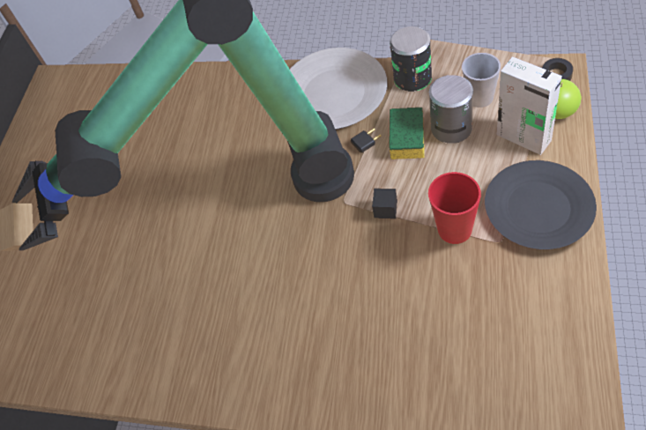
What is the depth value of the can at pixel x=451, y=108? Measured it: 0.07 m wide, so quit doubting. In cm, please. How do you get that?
Actual size ≈ 7.0 cm, as given
Endpoints: (430, 109), (471, 109)
Size in pixels = 471 − 430 = 41 px
Focal length ≈ 720 px
Depth = focal length × actual size / size in pixels = 720 × 7.0 / 41 = 122.9 cm
